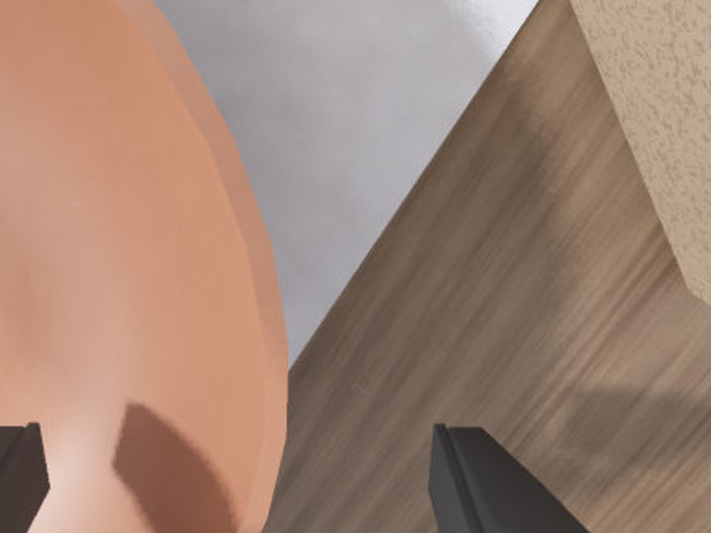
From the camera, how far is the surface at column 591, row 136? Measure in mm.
125 mm
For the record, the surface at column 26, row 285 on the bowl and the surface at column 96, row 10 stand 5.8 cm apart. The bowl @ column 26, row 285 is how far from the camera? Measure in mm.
124 mm
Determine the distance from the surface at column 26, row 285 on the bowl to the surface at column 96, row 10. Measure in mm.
58 mm
